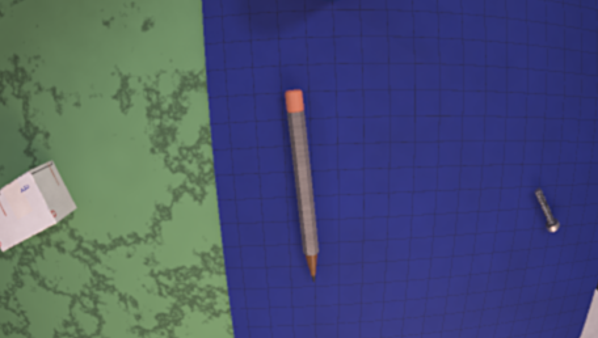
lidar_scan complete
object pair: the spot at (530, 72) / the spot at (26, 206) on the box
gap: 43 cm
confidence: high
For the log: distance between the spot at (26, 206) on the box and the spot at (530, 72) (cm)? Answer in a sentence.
Between the spot at (26, 206) on the box and the spot at (530, 72), the distance is 43cm.

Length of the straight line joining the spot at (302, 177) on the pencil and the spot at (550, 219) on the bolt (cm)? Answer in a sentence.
Measured point to point, the spot at (302, 177) on the pencil and the spot at (550, 219) on the bolt are 23cm apart.

